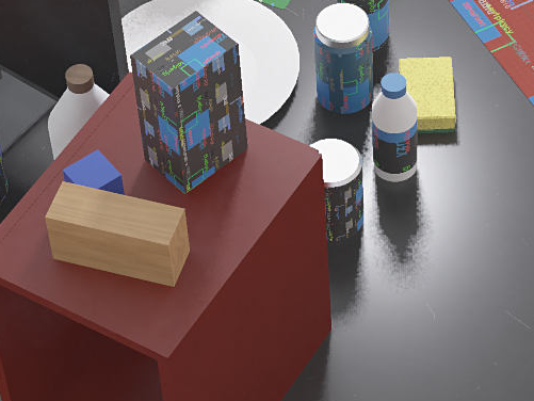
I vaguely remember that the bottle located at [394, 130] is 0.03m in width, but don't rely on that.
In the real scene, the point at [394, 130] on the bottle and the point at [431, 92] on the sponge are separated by 0.14m, point to point.
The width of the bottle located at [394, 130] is 0.05m.
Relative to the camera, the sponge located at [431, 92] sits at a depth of 2.92m.
